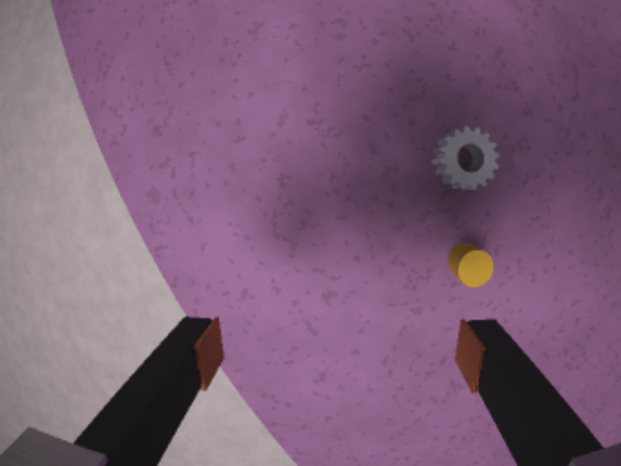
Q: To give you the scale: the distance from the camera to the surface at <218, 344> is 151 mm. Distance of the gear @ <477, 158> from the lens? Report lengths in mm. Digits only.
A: 238
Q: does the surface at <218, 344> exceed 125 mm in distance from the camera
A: yes
